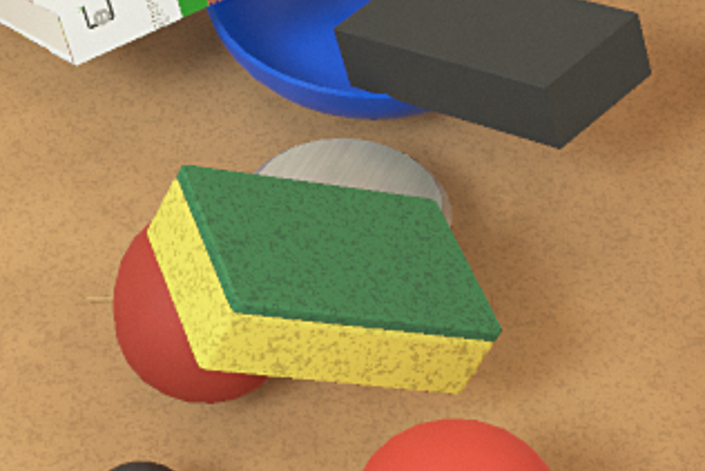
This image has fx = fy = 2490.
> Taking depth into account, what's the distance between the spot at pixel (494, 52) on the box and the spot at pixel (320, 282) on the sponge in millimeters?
161 mm.
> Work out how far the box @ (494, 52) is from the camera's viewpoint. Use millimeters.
976 mm.
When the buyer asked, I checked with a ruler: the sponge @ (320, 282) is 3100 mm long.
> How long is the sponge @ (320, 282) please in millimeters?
Roughly 117 mm. The 3100 mm figure must have the wrong number or unit.
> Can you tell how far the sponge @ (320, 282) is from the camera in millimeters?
864 mm.
